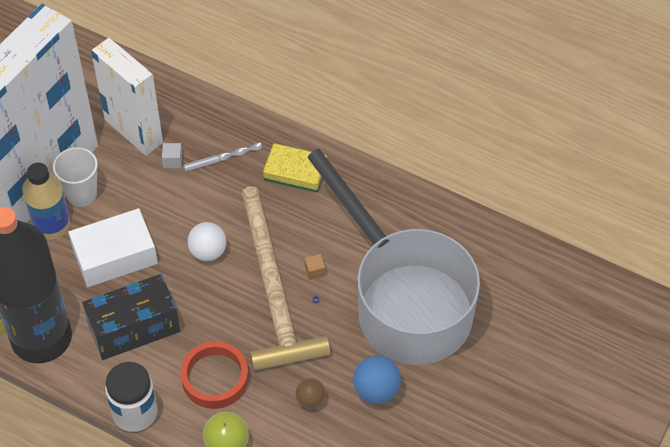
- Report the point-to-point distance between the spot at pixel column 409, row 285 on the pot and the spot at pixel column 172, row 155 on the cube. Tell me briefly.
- ~0.42 m
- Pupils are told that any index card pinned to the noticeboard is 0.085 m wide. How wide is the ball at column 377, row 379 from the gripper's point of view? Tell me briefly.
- roughly 0.07 m
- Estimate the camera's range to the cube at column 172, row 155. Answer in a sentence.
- The cube at column 172, row 155 sits about 2.42 m away.
